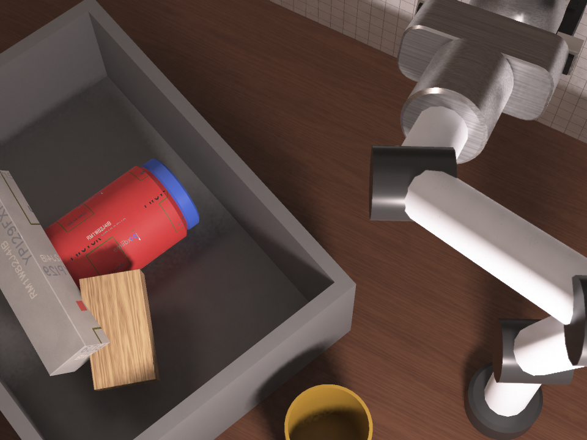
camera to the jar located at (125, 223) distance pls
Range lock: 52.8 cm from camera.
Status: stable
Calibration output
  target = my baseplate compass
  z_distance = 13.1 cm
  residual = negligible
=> The distance between the lens and the jar located at (125, 223) is 52.8 cm.
